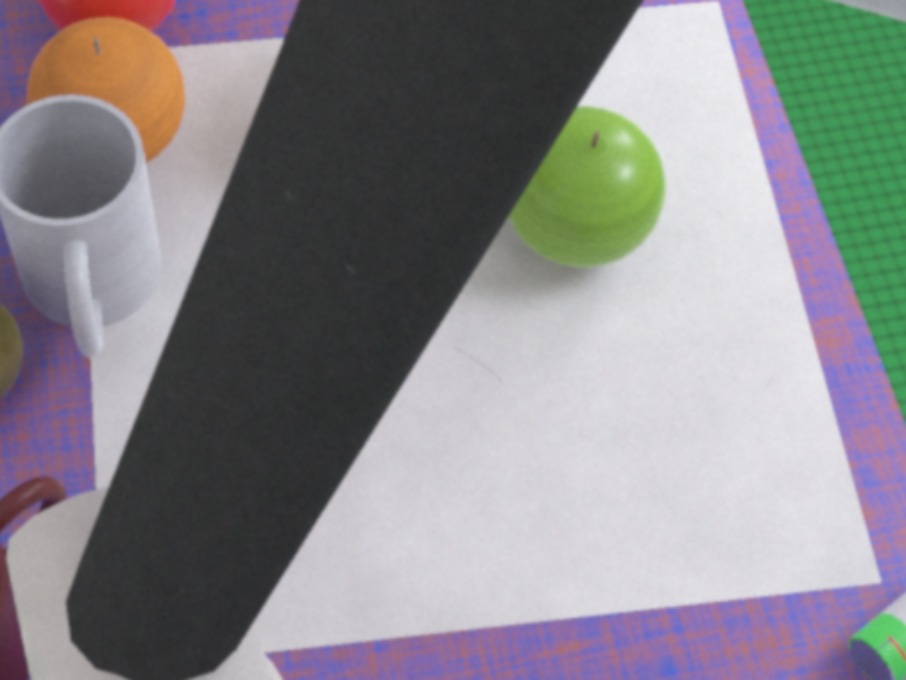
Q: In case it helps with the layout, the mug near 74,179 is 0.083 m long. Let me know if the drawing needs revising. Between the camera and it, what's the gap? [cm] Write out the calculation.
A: Real span ≈ 8.3 cm (as stated)
Opposite edges: (45, 98), (115, 320)
Apparent span = √((115 − 45)² + (320 − 98)²) = 233 px
Focal length ≈ 1720 px
Distance = focal length × real span / apparent span = 1720 × 8.3 / 233 = 61.3 cm
